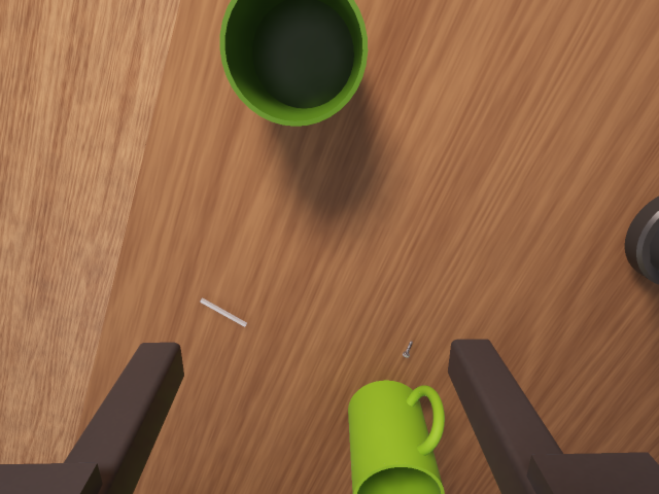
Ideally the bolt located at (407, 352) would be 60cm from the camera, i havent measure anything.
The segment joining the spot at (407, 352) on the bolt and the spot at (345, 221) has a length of 15.3cm.
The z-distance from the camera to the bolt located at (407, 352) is 44.9cm.
